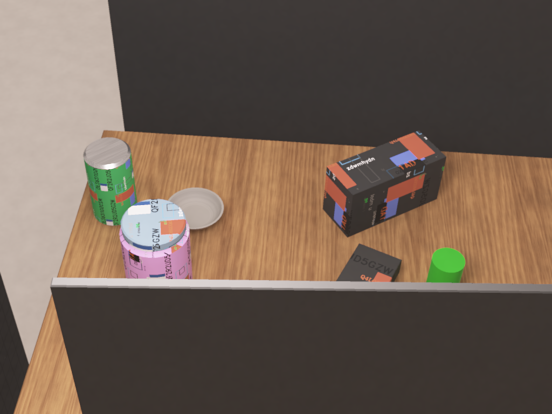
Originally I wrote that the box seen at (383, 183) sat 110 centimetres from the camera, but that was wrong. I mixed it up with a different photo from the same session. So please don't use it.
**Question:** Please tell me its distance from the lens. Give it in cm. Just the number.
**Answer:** 121

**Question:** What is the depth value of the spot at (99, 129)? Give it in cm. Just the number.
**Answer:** 283

